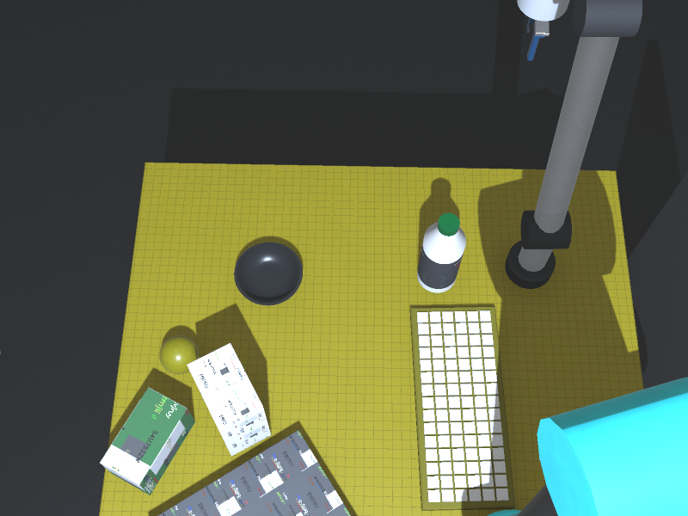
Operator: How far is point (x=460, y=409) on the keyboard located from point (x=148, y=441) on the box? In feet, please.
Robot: 1.5 ft.
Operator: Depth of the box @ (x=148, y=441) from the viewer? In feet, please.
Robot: 4 ft.
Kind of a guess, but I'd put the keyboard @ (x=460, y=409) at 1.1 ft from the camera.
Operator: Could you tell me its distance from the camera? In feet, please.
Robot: 4.3 ft.
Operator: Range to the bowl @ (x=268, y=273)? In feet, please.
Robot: 4.6 ft.
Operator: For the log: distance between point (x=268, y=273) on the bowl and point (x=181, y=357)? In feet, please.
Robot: 0.7 ft.
